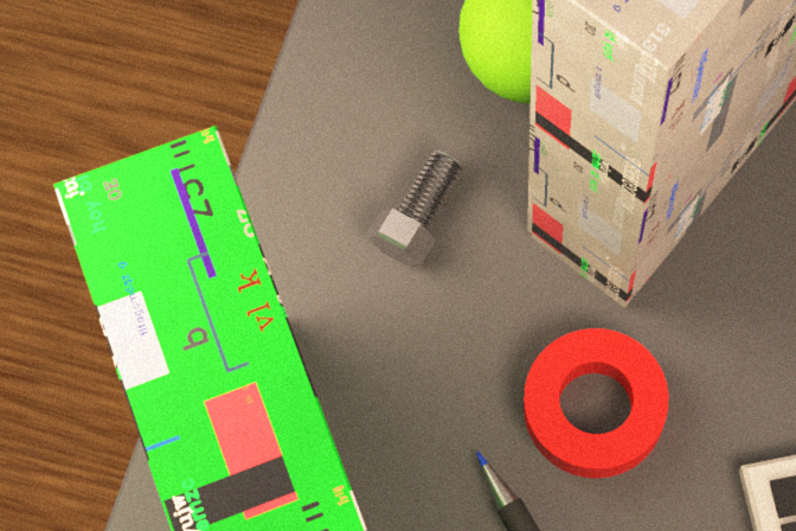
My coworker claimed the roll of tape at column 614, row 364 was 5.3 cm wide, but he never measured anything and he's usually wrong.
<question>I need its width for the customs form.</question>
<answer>6.1 cm</answer>
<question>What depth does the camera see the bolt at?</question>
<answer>87.1 cm</answer>
